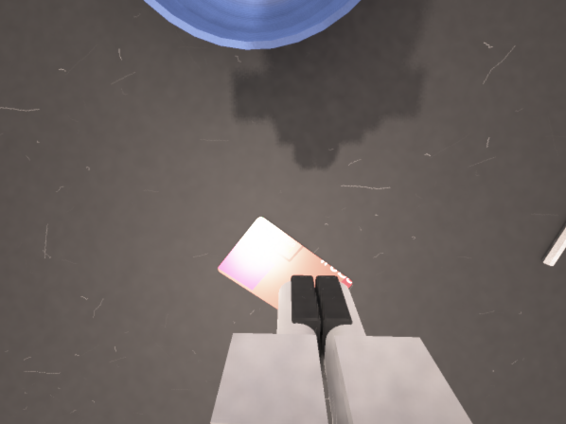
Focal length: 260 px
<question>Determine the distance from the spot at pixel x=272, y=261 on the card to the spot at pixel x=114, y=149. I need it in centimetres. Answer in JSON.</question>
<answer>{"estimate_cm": 12.7}</answer>
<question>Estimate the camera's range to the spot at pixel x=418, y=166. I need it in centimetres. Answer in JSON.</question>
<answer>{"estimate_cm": 16.7}</answer>
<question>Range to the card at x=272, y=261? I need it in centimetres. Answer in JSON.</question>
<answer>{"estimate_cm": 18.9}</answer>
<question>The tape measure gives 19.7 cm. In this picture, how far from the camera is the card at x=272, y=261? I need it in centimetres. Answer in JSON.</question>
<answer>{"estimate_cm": 19.7}</answer>
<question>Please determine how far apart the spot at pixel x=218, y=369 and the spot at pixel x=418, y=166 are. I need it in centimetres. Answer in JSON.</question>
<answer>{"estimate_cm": 23.5}</answer>
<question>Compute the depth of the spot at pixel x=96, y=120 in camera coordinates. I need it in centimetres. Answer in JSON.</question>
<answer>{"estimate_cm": 16.3}</answer>
